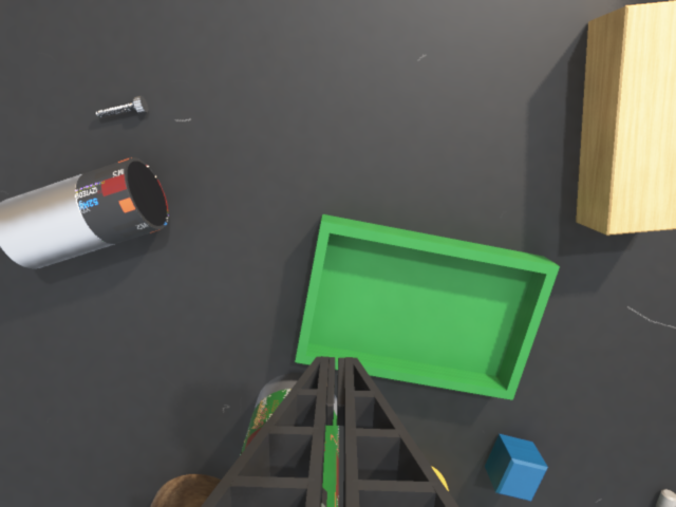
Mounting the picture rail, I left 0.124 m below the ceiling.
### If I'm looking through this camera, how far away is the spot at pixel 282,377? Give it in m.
0.236 m from the camera.

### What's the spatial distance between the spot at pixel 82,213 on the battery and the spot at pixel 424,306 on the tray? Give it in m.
Approximately 0.16 m.

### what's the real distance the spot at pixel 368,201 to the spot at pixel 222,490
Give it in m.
I'd say 0.142 m.

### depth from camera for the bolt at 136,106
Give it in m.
The depth is 0.194 m.

